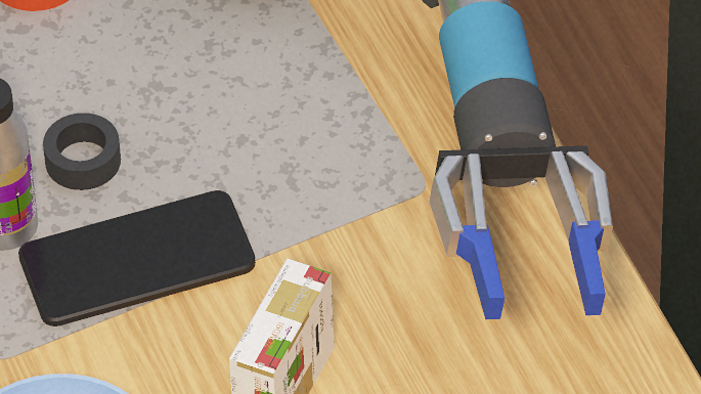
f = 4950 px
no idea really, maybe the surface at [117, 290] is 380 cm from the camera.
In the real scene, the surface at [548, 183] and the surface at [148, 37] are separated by 34 cm, point to point.
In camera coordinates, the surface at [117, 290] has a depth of 310 cm.
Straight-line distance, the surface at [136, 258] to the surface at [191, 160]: 9 cm.
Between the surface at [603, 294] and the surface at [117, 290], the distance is 33 cm.
